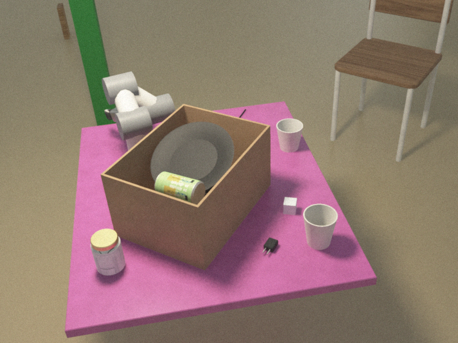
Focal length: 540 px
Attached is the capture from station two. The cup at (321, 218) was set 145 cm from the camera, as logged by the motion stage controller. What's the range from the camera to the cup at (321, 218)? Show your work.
Depth: about 145.0 cm (as stated)
No estimate is needed, so the answer is 145.0 cm.
